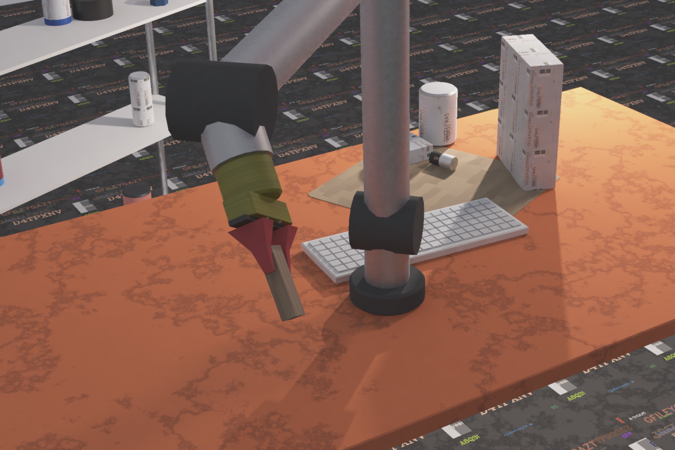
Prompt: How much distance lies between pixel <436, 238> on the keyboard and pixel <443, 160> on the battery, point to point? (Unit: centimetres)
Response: Somewhere around 30.7 centimetres.

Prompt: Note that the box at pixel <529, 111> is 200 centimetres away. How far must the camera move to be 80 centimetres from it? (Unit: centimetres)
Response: Going by the figure you gave, it's 120 centimetres.

